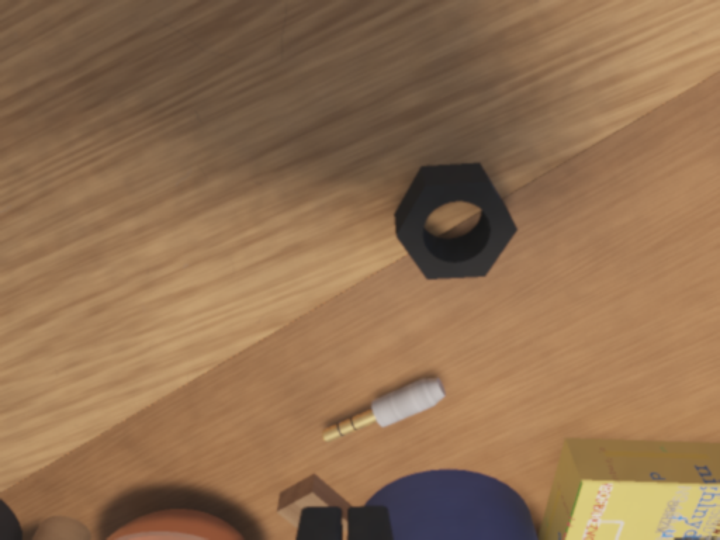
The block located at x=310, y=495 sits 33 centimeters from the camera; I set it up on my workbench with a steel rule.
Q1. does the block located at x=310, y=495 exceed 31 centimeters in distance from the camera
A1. Yes.

